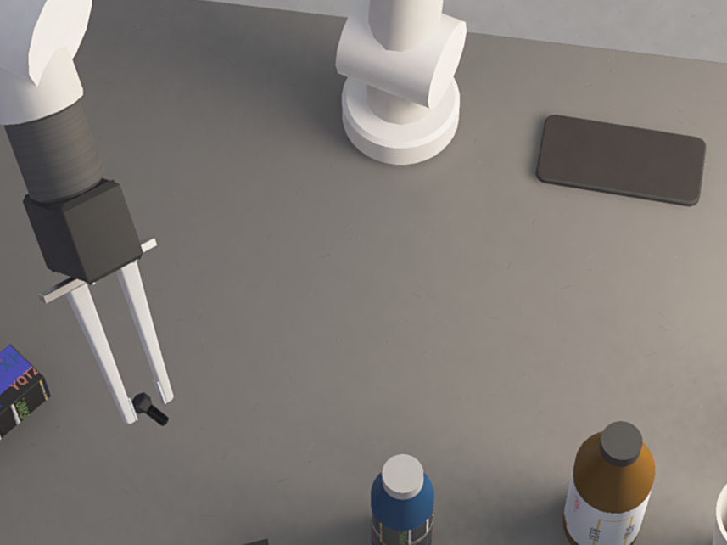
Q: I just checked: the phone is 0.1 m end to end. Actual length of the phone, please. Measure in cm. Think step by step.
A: Physical size = 10.0 cm (as stated)
Answer: 10.0 cm
